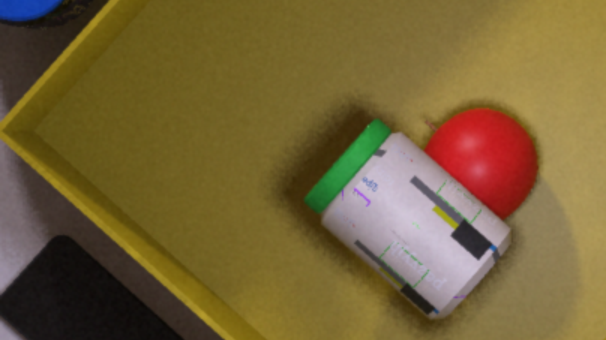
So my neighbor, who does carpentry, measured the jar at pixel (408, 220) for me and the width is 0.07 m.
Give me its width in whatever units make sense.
0.07 m.
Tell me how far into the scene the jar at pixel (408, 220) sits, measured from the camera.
3.14 m.
